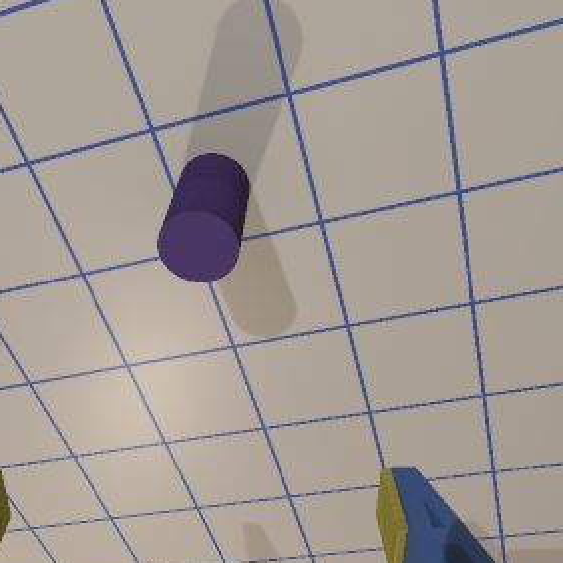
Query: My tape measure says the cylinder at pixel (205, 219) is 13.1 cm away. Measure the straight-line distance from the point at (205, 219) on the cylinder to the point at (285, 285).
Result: I get 4.5 cm.
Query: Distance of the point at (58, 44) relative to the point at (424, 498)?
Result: It comes to 11.2 cm.
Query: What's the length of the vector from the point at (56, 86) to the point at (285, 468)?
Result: Straight line: 12.5 cm.
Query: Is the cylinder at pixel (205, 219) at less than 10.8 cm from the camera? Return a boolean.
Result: False
